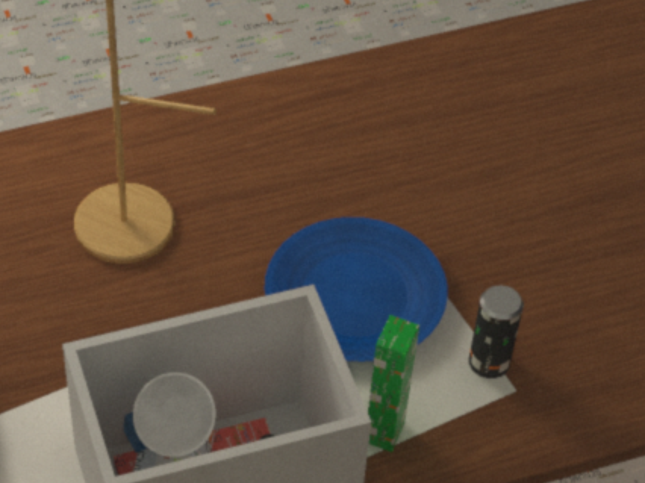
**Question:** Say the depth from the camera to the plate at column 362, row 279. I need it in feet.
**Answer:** Roughly 7.6 feet.

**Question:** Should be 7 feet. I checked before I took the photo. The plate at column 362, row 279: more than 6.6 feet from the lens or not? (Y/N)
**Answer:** Y.

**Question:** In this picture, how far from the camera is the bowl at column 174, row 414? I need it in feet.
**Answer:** Roughly 6 feet.

